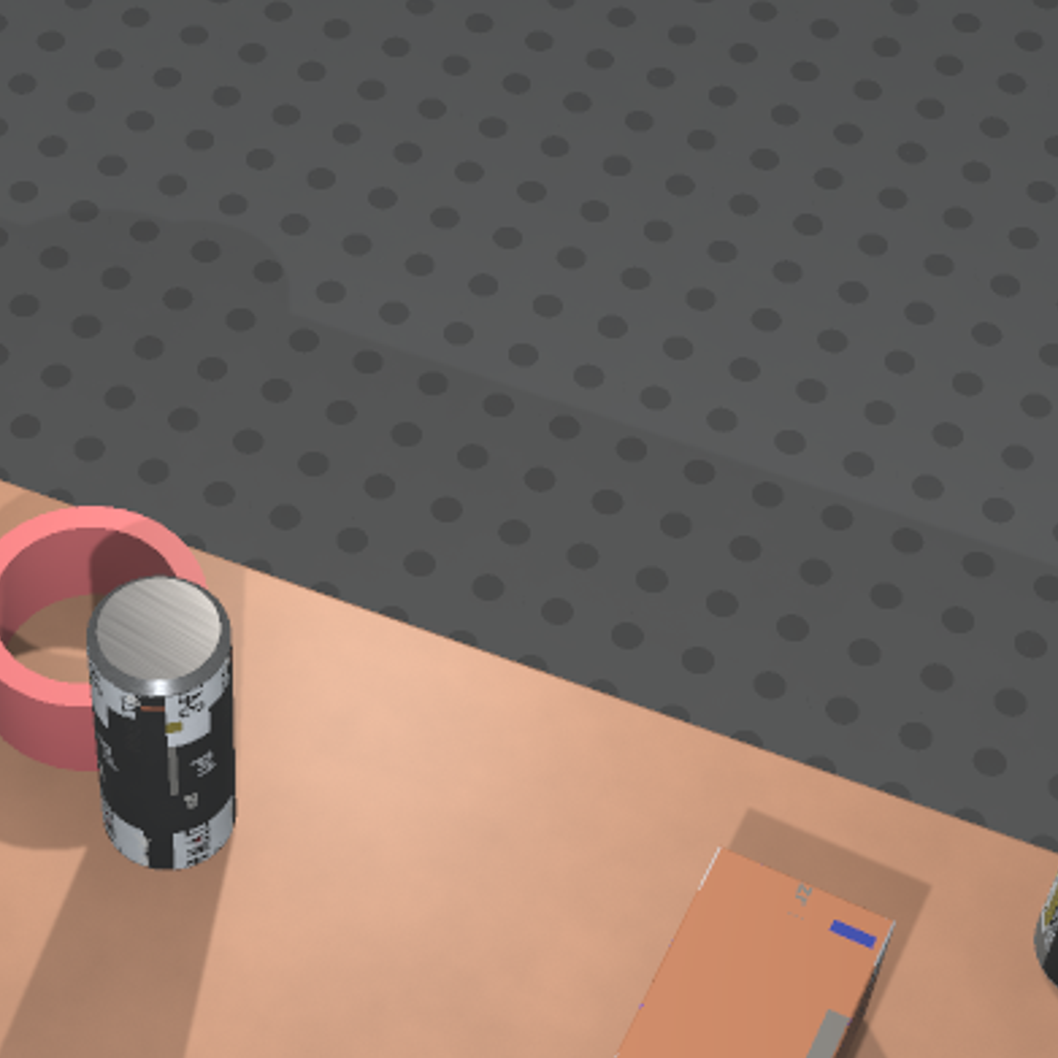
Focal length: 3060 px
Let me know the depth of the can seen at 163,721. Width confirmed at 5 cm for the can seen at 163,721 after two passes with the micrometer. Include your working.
Real span ≈ 5.0 cm (your figure)
Endpoints: (95, 725), (230, 721)
Apparent span = √((230 − 95)² + (725 − 721)²) = 135 px
Distance from the camera = focal length × real span / apparent span = 3060 × 5.0 / 135 = 113.3 cm
